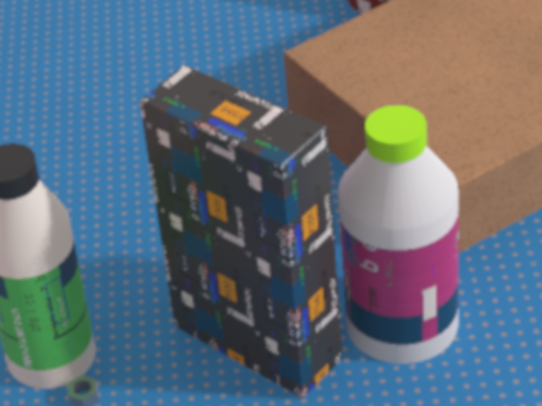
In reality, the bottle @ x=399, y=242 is 5.8 cm wide.
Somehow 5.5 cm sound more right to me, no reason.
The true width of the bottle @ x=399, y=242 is 5.8 cm.
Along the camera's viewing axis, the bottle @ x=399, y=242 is 86 cm out.
